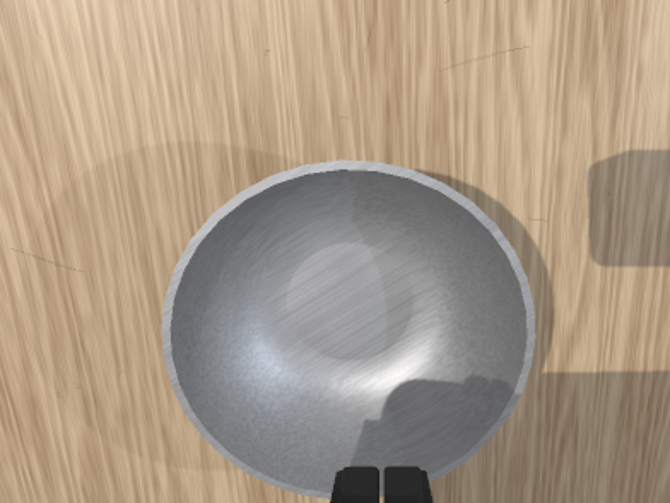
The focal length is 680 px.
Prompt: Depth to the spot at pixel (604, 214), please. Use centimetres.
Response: 27 cm or so.

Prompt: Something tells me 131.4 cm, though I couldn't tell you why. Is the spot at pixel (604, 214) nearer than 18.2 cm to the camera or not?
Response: No

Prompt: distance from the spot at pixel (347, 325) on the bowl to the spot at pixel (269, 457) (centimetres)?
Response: About 6.2 cm.

